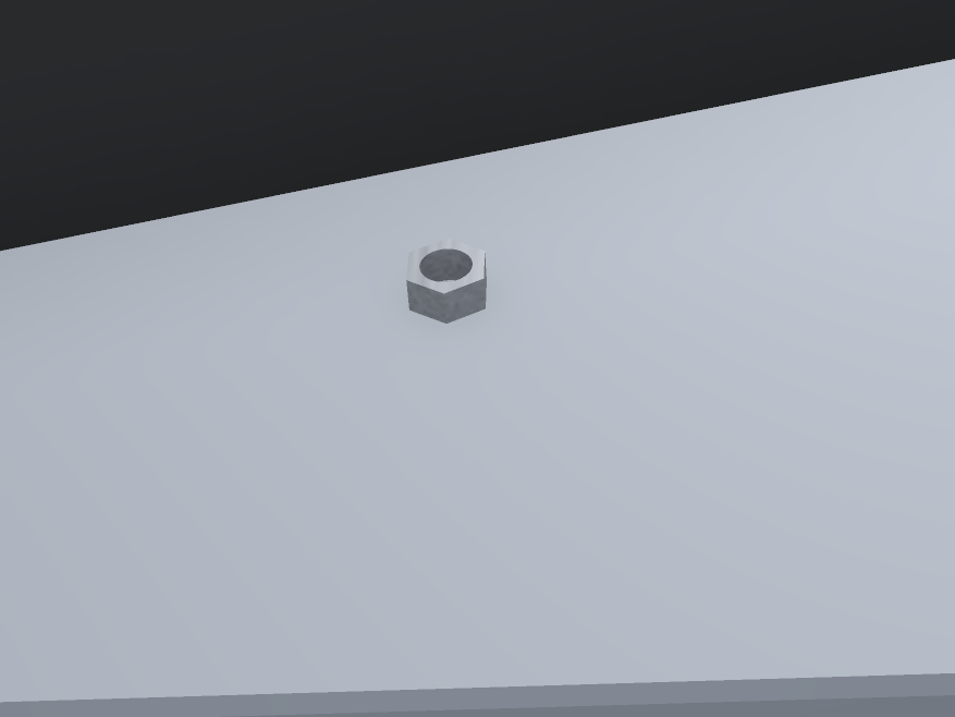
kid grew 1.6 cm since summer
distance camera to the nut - 29.7 cm.
